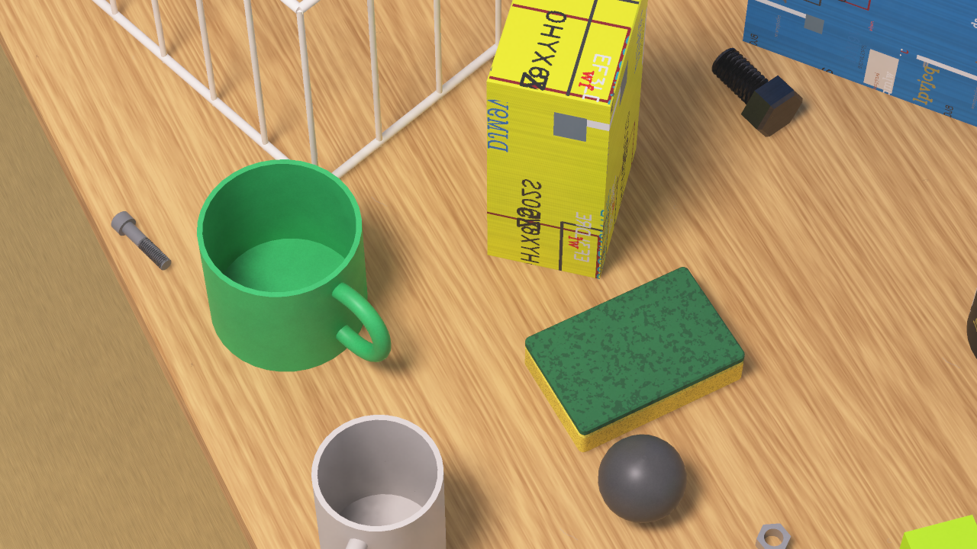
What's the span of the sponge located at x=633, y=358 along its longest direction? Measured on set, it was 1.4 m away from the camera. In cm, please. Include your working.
Depth ≈ 140.0 cm (given)
Edges: (546, 399), (720, 317)
Apparent span = √((720 - 546)² + (399 - 317)²) = 192 px
Focal length ≈ 2630 px
Physical span = depth · apparent span / focal length = 140.0 · 192 / 2630 = 10.2 cm
